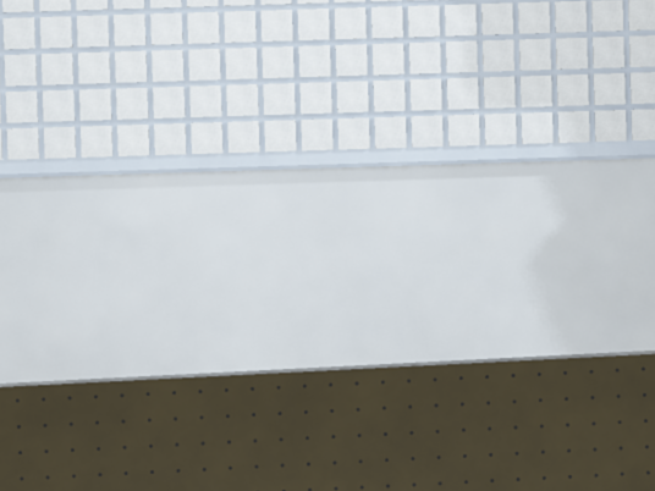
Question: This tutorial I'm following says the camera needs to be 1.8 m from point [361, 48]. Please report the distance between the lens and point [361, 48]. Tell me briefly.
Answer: The range from the camera to point [361, 48] is 1.64 m.

